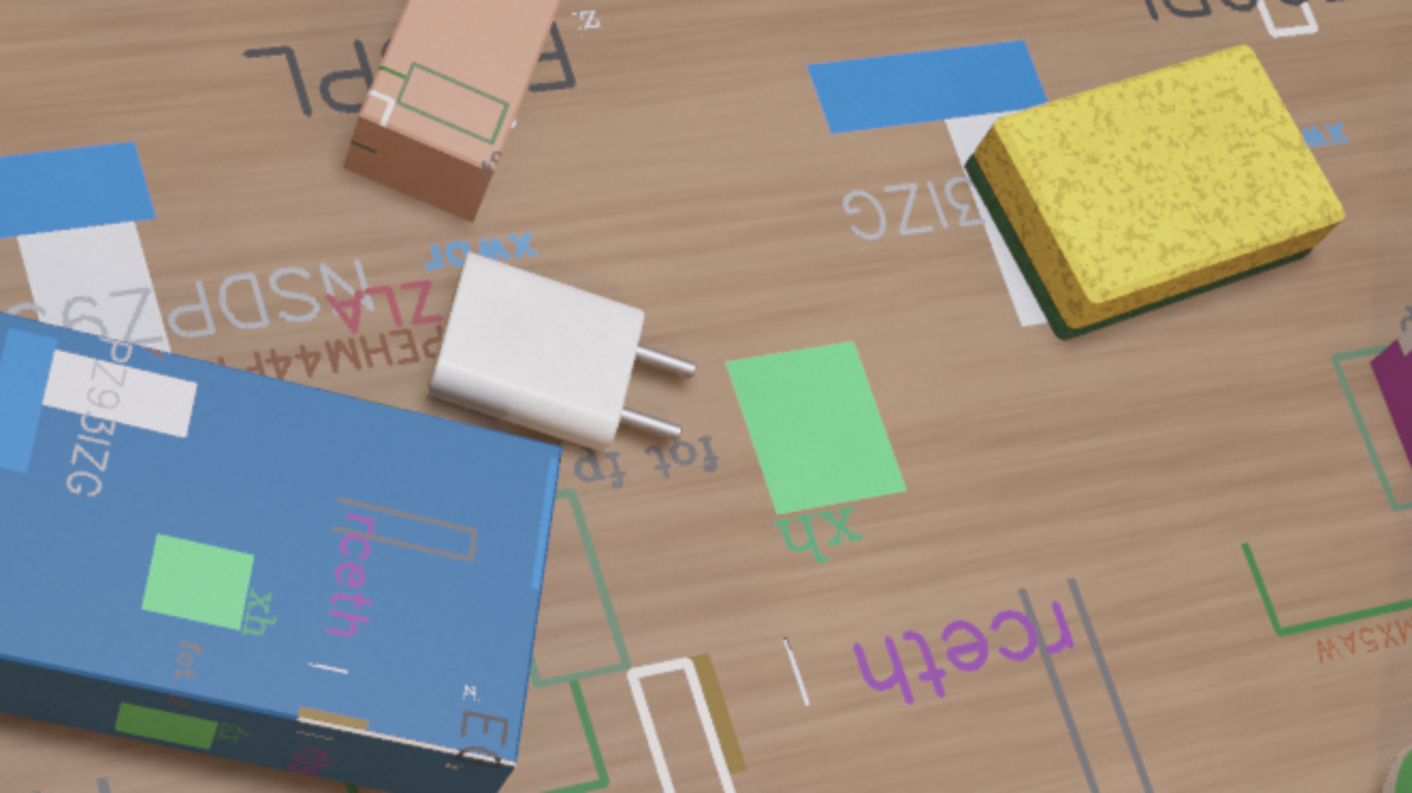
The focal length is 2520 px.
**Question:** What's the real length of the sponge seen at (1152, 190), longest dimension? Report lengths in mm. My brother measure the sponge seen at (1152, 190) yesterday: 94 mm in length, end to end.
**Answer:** 94 mm.

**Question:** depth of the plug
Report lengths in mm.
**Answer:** About 641 mm.

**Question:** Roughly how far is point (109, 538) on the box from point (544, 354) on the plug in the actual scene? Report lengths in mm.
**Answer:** About 130 mm.

